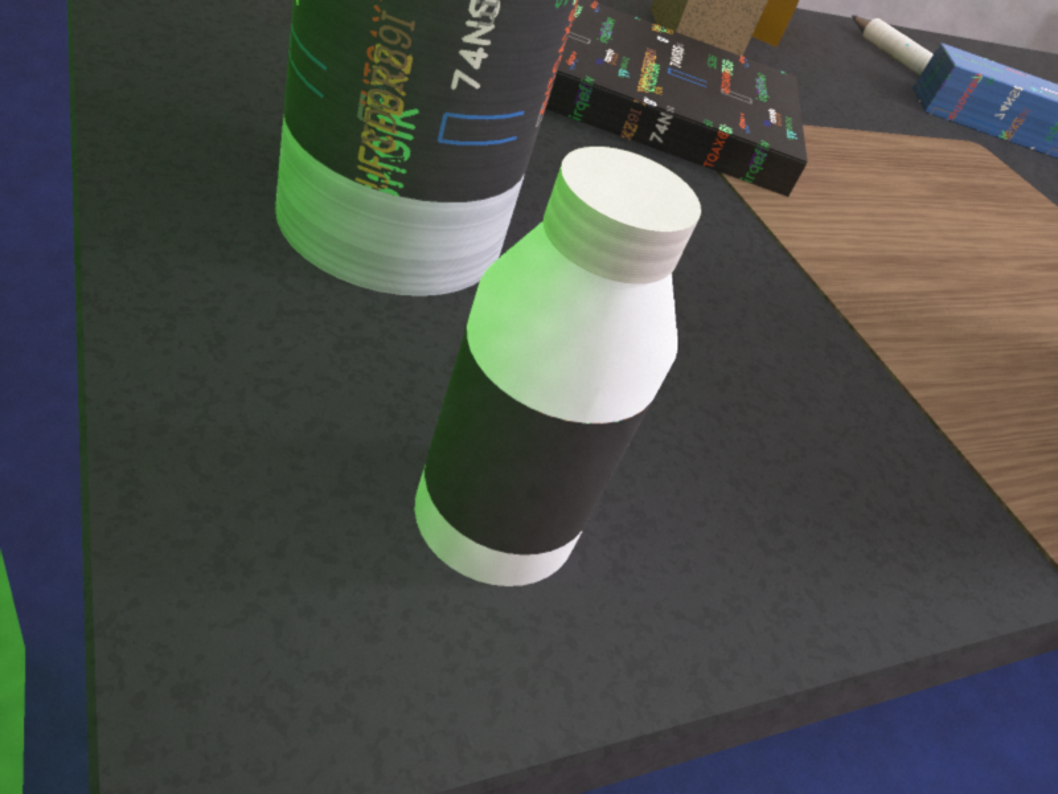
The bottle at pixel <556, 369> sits 17.8cm from the camera.
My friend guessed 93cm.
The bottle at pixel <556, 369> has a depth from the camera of 17.8cm.
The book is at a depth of 44.9cm.
